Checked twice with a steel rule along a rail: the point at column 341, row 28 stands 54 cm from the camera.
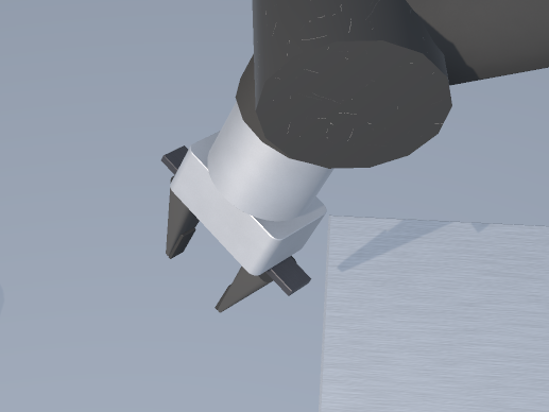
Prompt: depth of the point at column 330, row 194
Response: 162.1 cm

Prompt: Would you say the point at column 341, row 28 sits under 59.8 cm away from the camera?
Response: yep

